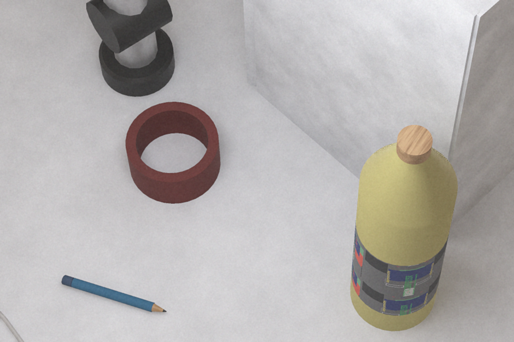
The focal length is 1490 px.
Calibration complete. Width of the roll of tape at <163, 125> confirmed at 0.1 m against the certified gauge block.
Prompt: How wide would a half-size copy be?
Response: 0.05 m

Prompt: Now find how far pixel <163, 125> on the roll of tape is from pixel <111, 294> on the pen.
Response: Roughly 0.21 m

